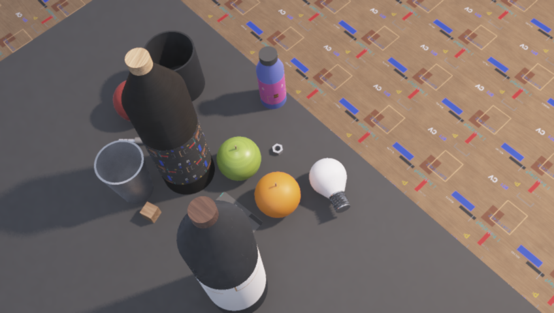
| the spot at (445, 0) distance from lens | 2.12m |
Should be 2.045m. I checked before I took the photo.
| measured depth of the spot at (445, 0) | 2.045m |
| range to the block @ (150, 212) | 0.877m |
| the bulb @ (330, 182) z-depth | 0.849m |
